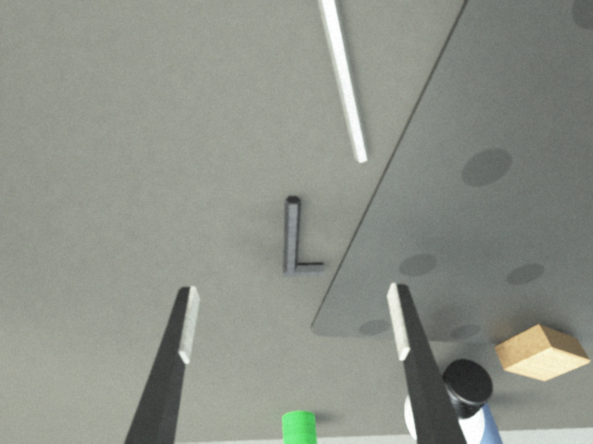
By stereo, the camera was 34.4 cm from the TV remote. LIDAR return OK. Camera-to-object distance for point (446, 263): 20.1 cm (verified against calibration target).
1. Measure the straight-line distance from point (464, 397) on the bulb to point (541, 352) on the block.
5.8 cm.
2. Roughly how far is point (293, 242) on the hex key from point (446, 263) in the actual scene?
8.3 cm.
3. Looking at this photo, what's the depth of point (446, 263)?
20.1 cm.
